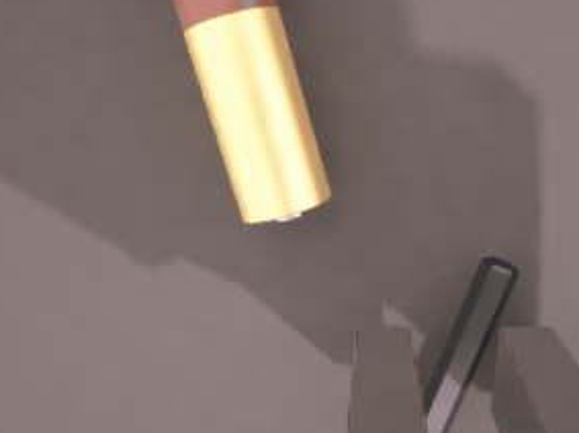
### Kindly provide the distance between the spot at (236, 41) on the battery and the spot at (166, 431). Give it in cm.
The distance from the spot at (236, 41) on the battery to the spot at (166, 431) is 7.7 cm.

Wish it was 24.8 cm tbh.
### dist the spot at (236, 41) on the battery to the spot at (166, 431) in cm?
The 3D distance between the spot at (236, 41) on the battery and the spot at (166, 431) comes to 7.7 cm.

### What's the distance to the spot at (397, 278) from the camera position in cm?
The distance from the camera to the spot at (397, 278) is 10.7 cm.

